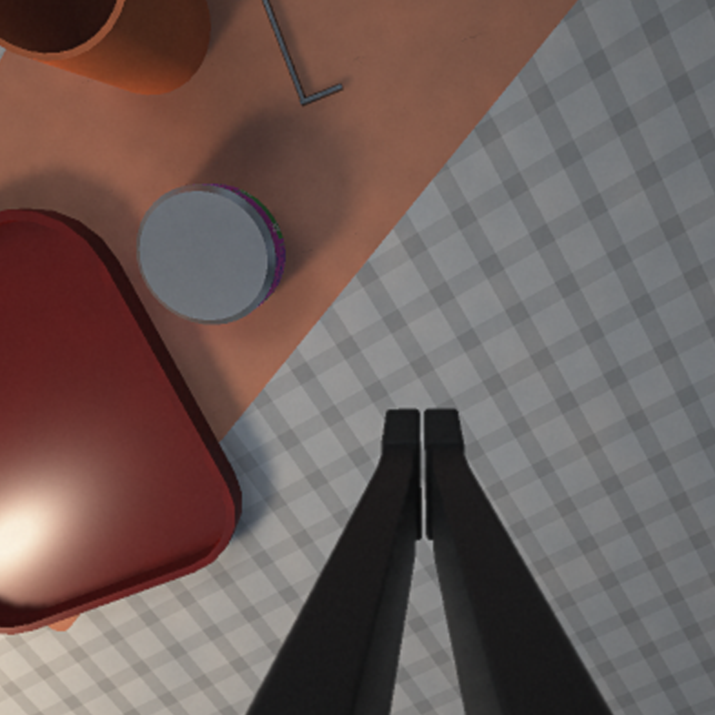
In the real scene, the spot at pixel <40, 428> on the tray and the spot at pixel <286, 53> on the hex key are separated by 310 mm, point to point.
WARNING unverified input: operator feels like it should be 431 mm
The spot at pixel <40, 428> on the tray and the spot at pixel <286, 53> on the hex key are 310 mm apart.
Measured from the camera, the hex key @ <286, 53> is 331 mm away.
